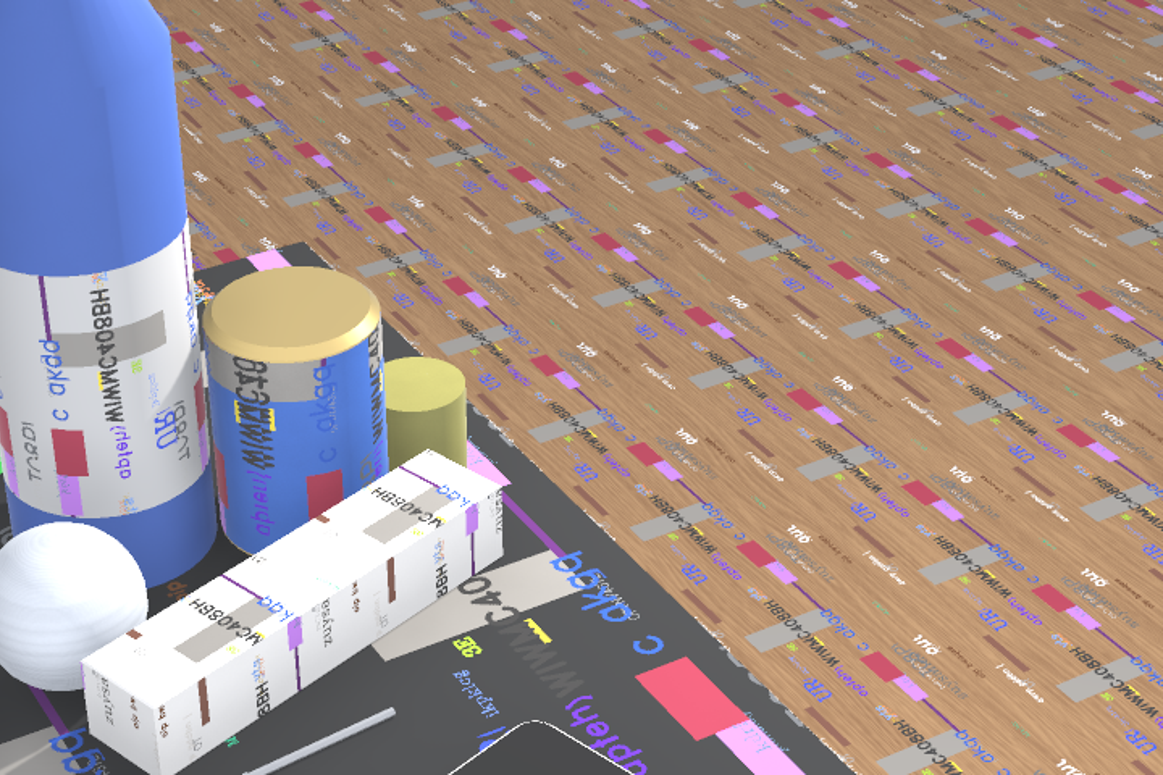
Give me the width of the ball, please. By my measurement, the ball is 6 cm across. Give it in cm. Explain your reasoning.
Physical size ~ 6.0 cm, as given
No estimate is needed, so the answer is 6.0 cm.
